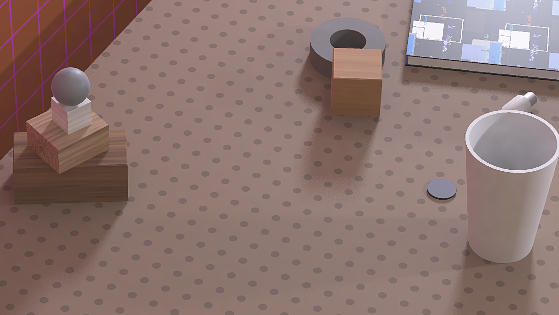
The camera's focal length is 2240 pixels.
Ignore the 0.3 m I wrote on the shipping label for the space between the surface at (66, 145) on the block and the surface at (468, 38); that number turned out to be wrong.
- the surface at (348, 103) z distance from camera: 1.9 m.
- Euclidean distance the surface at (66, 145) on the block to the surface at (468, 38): 0.4 m.
